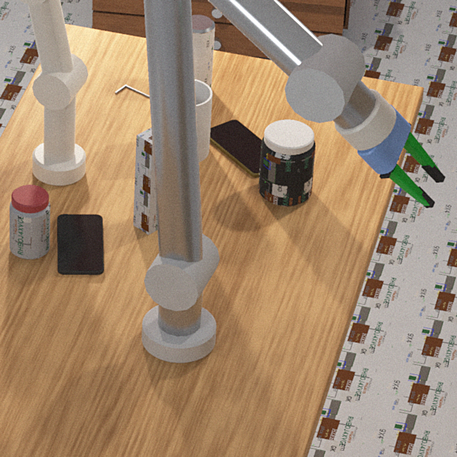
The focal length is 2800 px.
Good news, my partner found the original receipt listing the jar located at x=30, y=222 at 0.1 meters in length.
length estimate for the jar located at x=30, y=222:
0.1 meters
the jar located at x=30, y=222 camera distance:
3.7 meters
